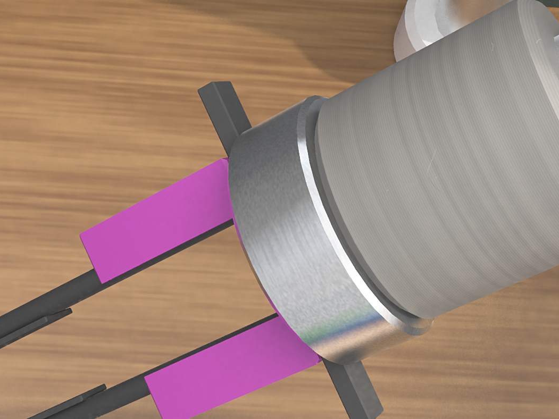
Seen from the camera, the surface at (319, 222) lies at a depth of 11 in.
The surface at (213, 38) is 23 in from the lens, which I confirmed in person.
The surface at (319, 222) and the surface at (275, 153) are 1 in apart.
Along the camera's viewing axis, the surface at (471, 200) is 11 in out.
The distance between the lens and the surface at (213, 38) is 23 in.
